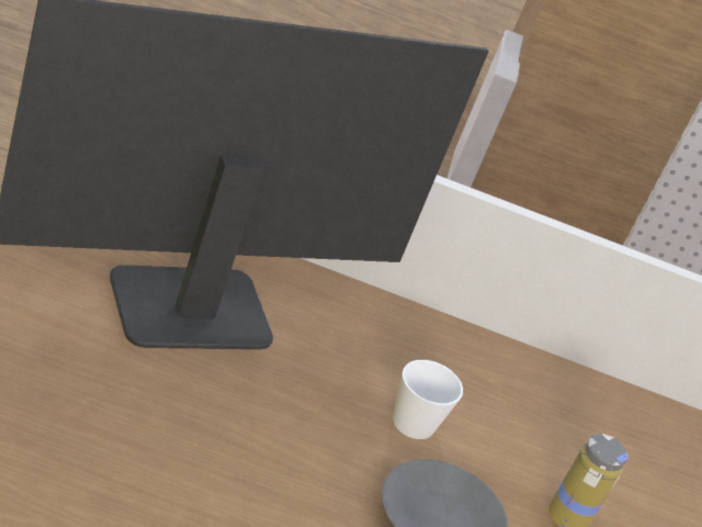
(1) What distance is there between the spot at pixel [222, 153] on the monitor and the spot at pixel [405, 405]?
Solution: approx. 0.43 m
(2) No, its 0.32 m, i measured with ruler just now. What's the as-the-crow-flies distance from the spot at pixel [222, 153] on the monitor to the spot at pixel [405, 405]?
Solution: 0.32 m
